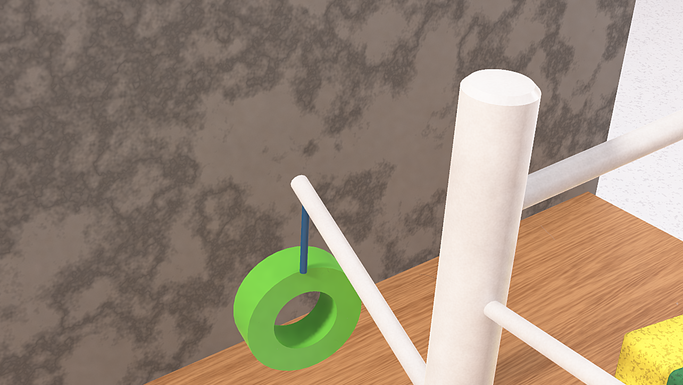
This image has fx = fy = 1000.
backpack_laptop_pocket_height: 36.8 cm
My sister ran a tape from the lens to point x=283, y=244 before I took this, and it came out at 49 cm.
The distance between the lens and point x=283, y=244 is 49 cm.
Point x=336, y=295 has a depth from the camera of 37.5 cm.
